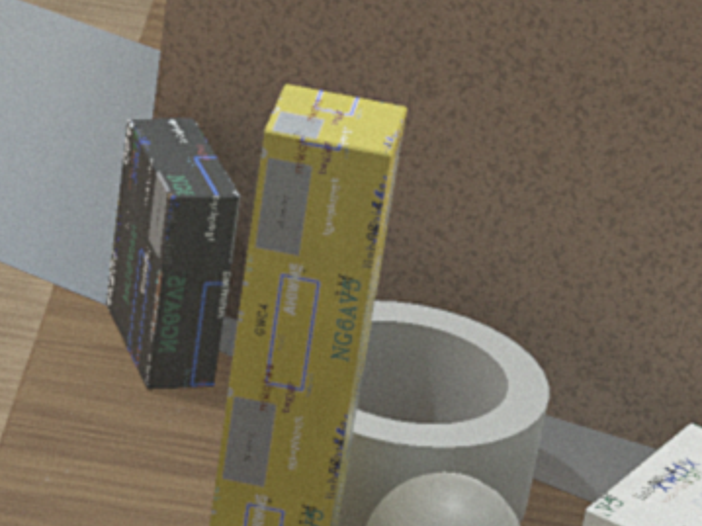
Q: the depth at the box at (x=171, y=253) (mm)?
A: 1100
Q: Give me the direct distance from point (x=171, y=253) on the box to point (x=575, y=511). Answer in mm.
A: 182
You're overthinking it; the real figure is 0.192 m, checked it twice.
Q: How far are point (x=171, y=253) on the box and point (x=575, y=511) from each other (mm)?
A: 192
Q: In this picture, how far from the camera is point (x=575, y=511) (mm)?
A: 1156
